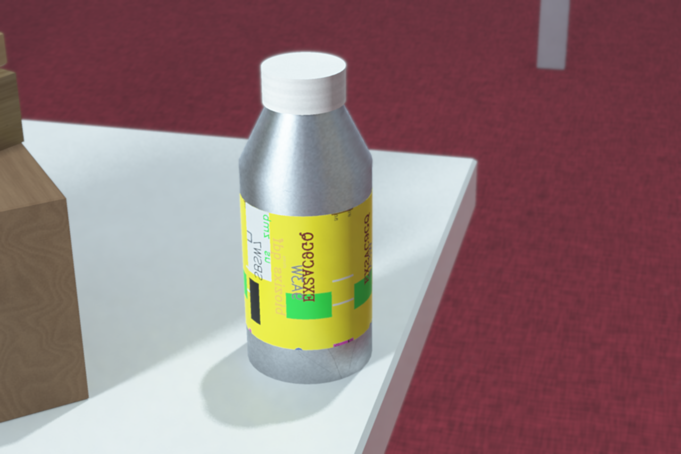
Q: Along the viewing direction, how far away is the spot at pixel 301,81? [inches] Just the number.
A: 17
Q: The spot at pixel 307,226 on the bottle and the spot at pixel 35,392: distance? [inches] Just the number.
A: 4.5
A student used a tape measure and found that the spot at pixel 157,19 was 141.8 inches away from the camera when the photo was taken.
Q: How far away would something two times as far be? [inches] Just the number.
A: 283.6
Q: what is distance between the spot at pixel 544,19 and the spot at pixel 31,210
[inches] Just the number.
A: 110.5
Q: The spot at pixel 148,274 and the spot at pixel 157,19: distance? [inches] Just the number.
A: 123.5
